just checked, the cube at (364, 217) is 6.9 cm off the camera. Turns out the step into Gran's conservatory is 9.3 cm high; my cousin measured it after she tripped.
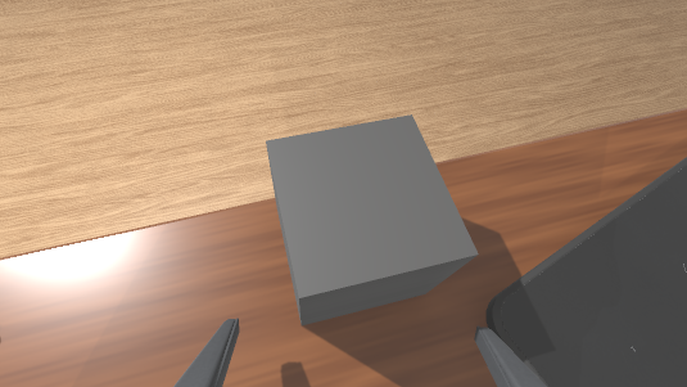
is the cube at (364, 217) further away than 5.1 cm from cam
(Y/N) Y
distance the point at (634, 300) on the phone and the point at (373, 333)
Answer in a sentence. Between the point at (634, 300) on the phone and the point at (373, 333), the distance is 6.6 cm.
